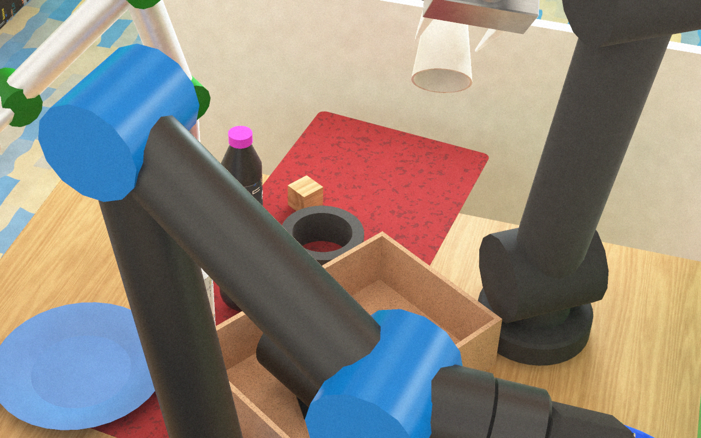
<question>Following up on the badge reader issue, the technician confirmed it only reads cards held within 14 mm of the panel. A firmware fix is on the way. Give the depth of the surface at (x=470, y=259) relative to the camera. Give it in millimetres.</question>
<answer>1570 mm</answer>
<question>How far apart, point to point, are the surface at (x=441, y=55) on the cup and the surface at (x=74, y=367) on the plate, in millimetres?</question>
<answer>590 mm</answer>
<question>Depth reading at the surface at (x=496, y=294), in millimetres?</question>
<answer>1416 mm</answer>
